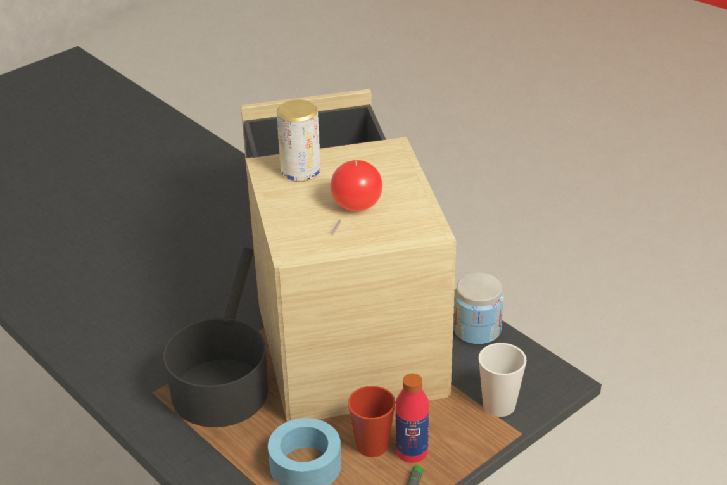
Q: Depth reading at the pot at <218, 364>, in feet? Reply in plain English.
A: Measured from the camera, the pot at <218, 364> is 6.8 ft away.
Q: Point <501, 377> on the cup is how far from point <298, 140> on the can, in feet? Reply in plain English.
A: Measured point to point, point <298, 140> on the can and point <501, 377> on the cup are 1.6 ft apart.
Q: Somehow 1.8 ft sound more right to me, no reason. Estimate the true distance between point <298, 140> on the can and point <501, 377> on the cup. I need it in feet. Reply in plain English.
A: From point <298, 140> on the can to point <501, 377> on the cup it is 1.6 ft.
